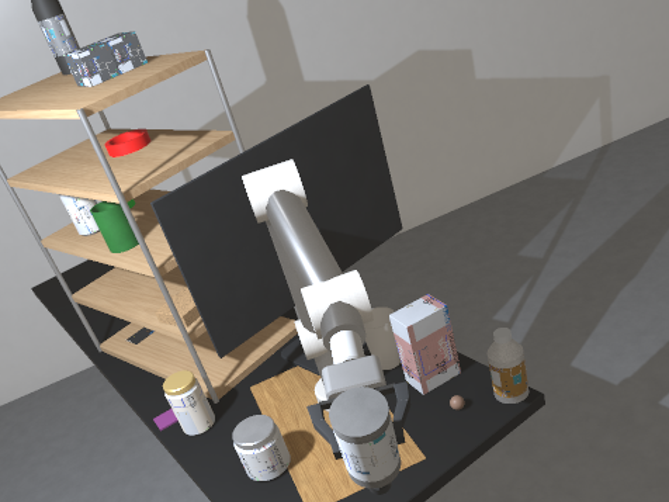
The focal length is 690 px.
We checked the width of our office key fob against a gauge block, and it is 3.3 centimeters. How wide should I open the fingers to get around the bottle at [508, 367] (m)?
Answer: 0.06 m
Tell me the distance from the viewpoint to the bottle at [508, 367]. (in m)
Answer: 1.2 m
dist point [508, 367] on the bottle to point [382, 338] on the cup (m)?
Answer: 0.273 m
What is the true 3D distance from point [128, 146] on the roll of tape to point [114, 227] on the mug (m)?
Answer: 0.179 m
